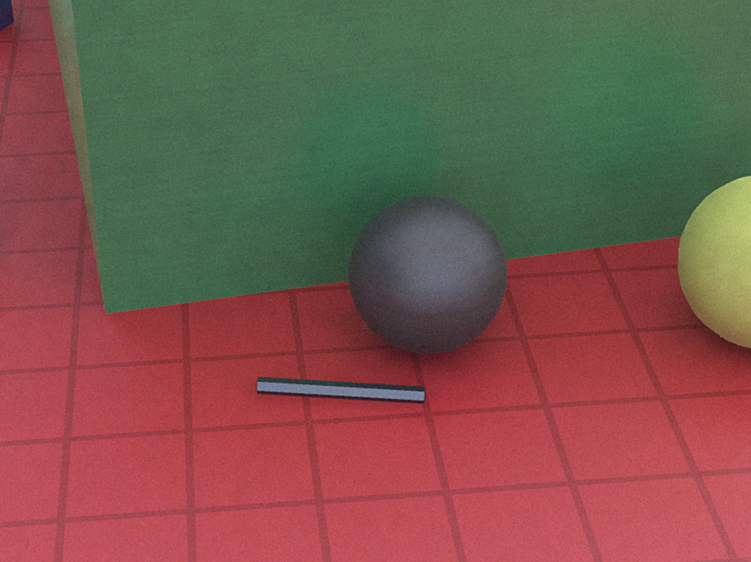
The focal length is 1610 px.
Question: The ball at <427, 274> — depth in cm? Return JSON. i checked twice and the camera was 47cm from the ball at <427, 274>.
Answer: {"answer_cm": 47}

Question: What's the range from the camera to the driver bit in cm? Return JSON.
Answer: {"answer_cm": 48}

